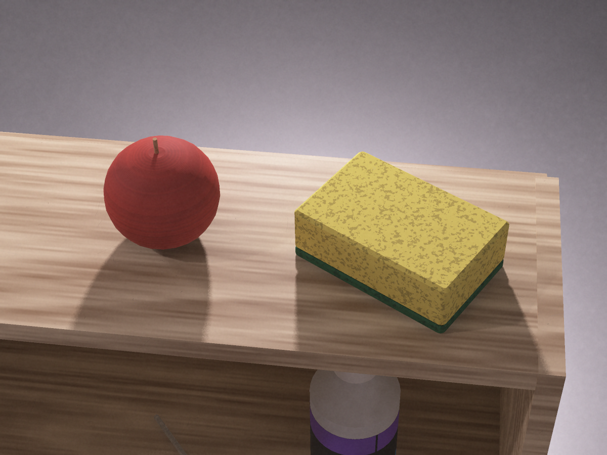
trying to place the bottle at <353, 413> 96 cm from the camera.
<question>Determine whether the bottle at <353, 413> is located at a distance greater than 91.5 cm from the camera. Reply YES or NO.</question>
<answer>NO.</answer>
